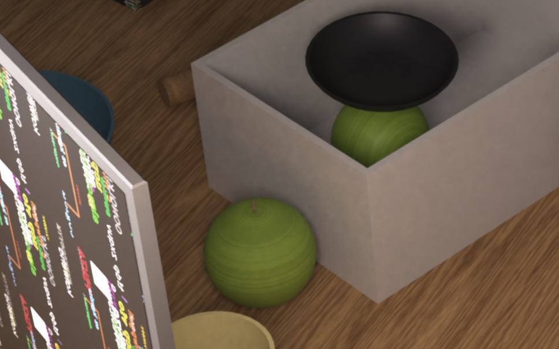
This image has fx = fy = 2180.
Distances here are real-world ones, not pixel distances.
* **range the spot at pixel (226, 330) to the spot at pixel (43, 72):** 41 centimeters
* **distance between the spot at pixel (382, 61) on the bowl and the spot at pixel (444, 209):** 15 centimeters
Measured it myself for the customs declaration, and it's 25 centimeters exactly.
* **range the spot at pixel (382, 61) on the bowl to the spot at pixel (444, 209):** 25 centimeters
